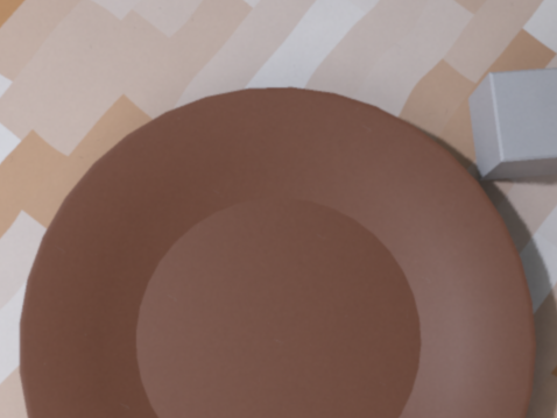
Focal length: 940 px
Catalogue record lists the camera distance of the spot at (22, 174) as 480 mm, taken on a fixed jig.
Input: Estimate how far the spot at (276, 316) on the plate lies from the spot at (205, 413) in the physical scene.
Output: approximately 59 mm
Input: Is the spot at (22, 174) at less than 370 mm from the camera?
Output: no
